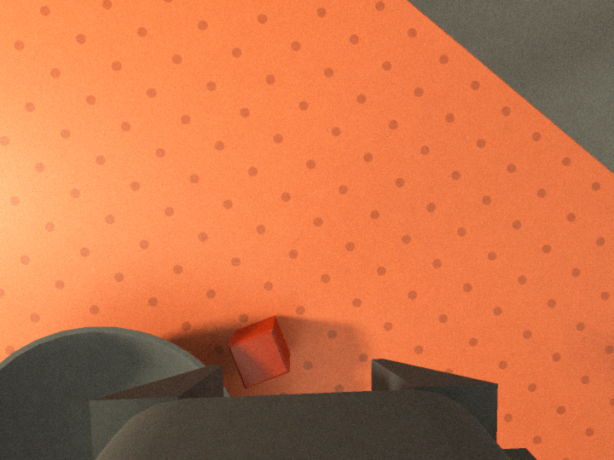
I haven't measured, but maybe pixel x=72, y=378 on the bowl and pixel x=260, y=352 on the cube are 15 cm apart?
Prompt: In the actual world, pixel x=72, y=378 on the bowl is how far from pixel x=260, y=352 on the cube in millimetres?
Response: Measured in 3D, the distance from pixel x=72, y=378 on the bowl to pixel x=260, y=352 on the cube is 131 mm.

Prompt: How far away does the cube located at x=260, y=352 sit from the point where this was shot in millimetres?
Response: In camera coordinates, the cube located at x=260, y=352 has a depth of 205 mm.

